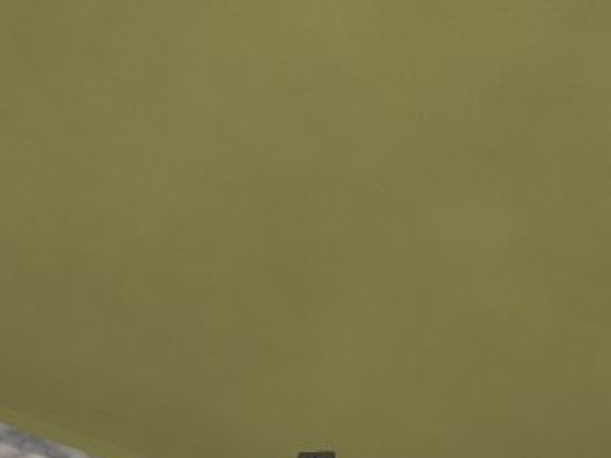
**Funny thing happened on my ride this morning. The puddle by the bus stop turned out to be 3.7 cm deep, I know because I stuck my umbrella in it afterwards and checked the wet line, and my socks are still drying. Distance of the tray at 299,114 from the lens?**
The tray at 299,114 sits about 23.9 cm away.

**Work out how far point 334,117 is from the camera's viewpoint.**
Roughly 23.8 cm from the viewpoint.

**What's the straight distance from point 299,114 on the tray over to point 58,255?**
Looks like 7.1 cm.

